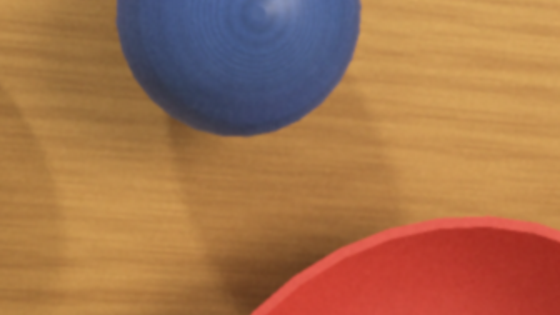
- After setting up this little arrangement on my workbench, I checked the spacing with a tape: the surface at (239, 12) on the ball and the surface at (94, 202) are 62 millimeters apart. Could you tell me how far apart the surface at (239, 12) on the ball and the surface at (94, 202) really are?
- 62 millimeters.
